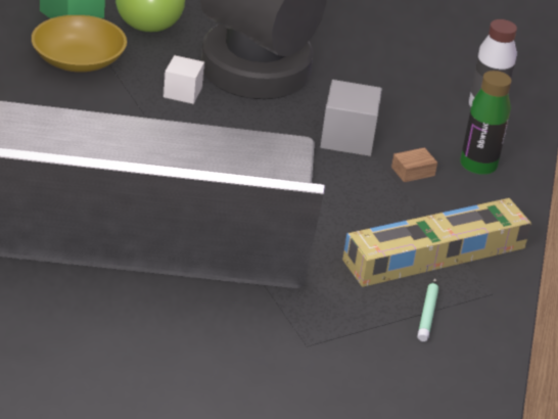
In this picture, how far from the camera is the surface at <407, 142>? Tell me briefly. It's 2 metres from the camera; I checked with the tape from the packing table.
From what you told me, 2 metres.
